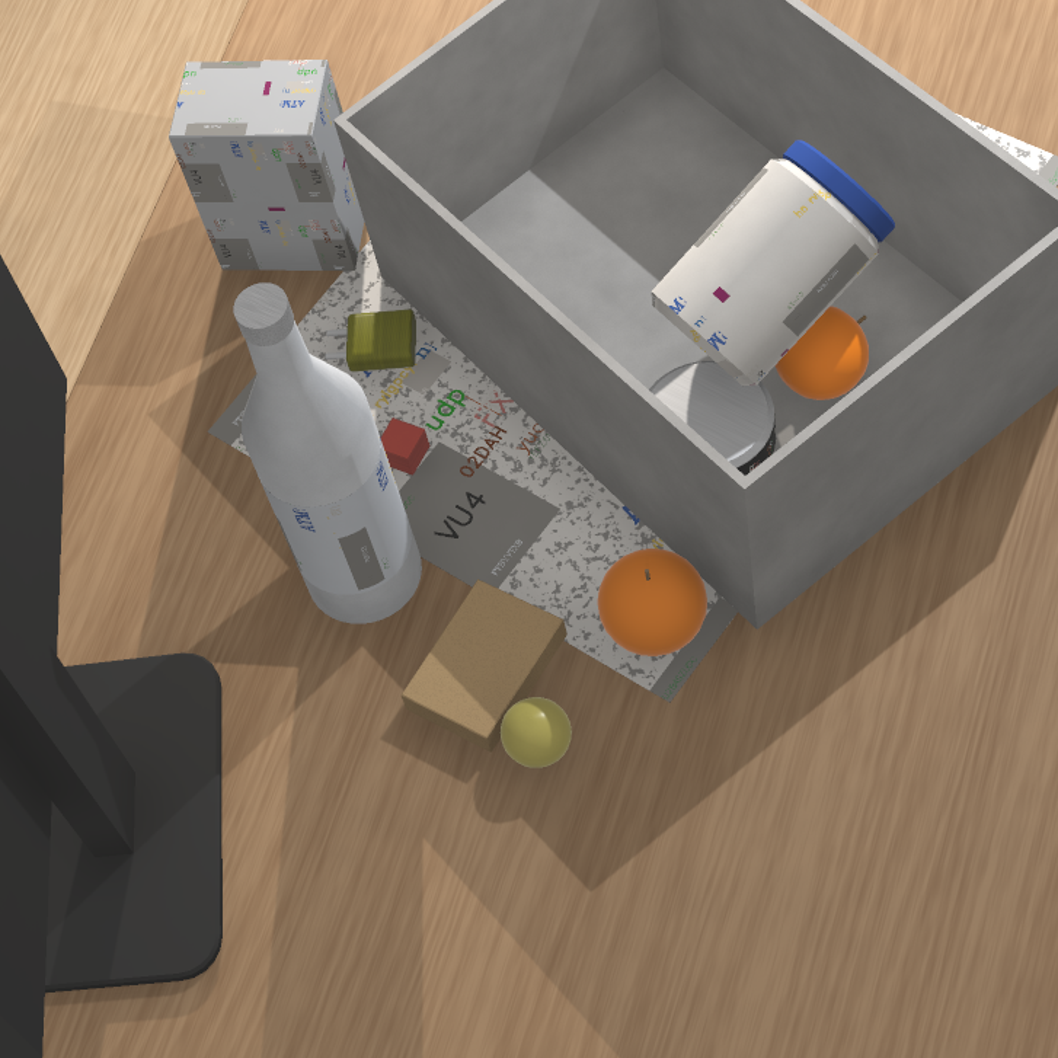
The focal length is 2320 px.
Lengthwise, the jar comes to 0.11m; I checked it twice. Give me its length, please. 0.11m.
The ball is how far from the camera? Around 1.16m.
